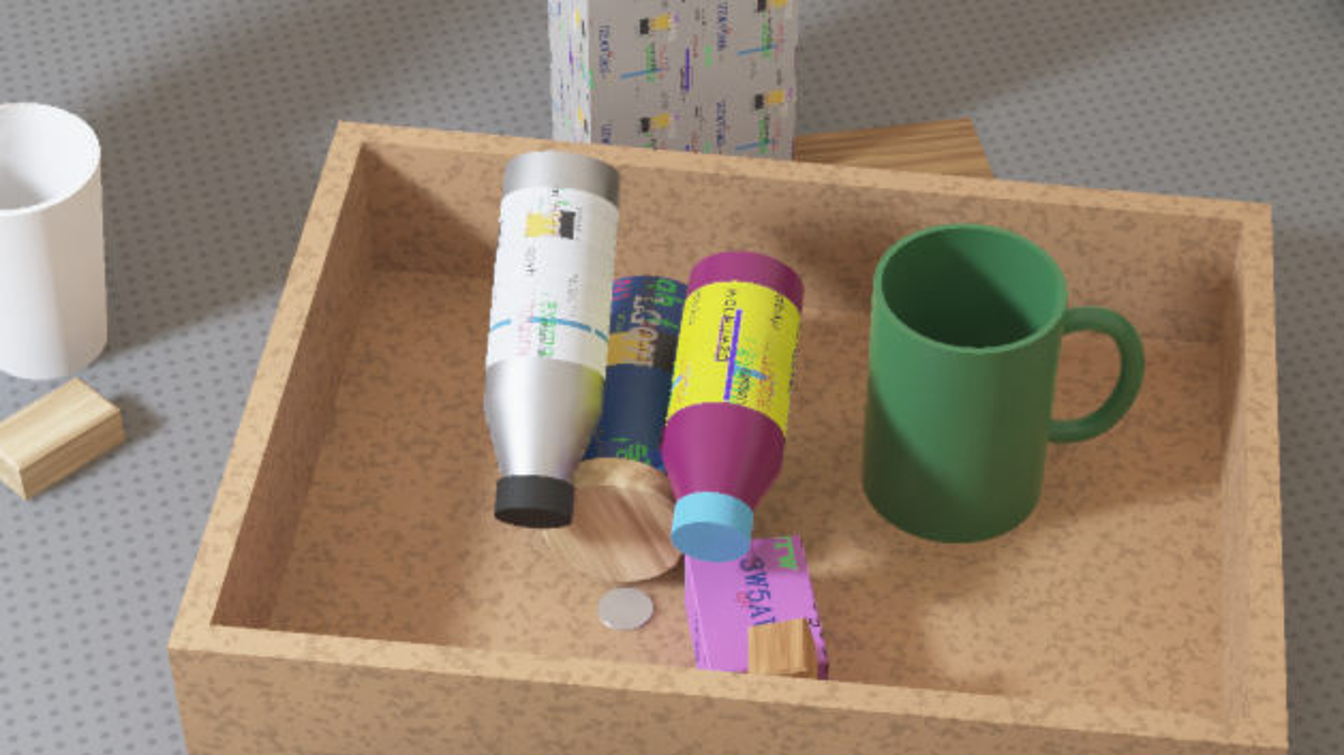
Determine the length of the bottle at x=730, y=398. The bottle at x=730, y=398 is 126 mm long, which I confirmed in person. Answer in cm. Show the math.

True size = 12.6 cm (as stated)
Answer: 12.6 cm
